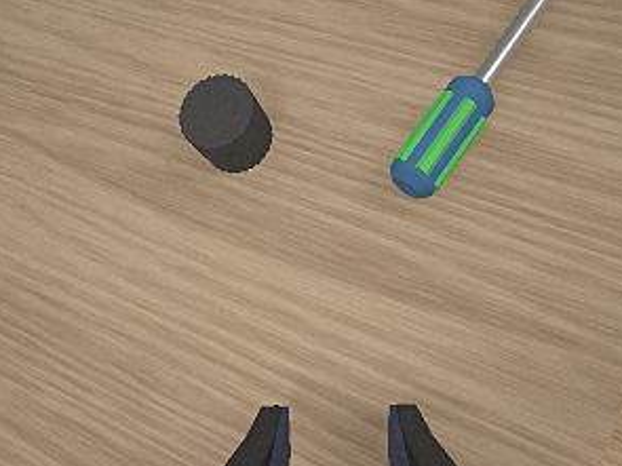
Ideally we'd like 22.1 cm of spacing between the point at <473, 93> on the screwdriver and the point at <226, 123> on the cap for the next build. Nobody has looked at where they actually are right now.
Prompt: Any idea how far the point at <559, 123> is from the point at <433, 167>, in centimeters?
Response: Roughly 5.2 cm.

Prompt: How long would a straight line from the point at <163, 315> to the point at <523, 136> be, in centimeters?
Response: Looks like 15.3 cm.

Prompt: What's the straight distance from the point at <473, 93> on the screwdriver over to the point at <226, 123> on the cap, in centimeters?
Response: I'd say 8.7 cm.

